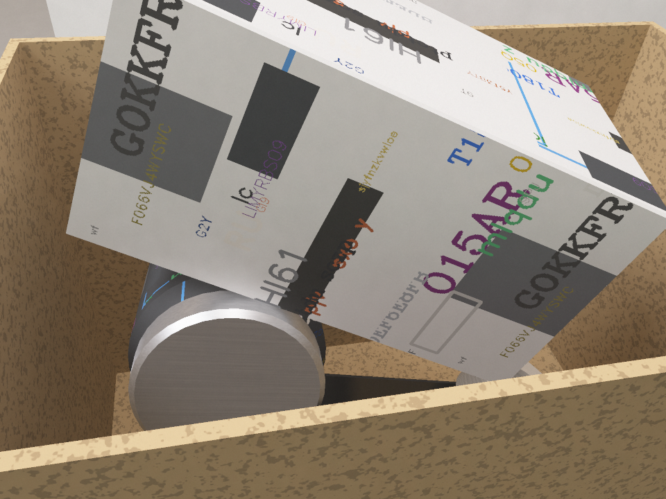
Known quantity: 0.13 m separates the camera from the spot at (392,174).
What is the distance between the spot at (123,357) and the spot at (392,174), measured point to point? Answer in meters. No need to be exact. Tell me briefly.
Straight line: 0.23 m.
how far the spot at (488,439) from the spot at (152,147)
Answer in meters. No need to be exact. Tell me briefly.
Straight line: 0.09 m.
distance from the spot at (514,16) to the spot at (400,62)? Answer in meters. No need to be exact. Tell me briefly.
0.42 m
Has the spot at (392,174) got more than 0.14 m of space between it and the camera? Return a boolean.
False
